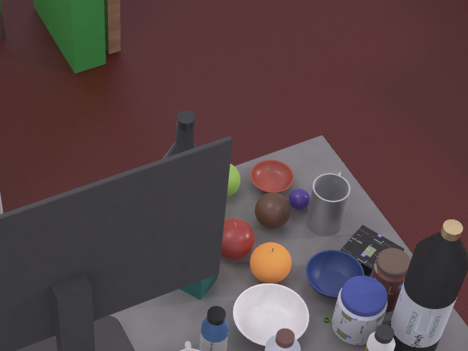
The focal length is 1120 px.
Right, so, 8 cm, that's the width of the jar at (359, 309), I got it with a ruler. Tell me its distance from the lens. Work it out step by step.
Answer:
Real size: about 8.0 cm (given)
Edges: (336, 303), (384, 317)
Size in the image = sqrt((384 - 336)^2 + (317 - 303)^2) = 50 px
Depth = focal length * real size / size in the image = 1120 * 8.0 / 50 = 179.2 cm
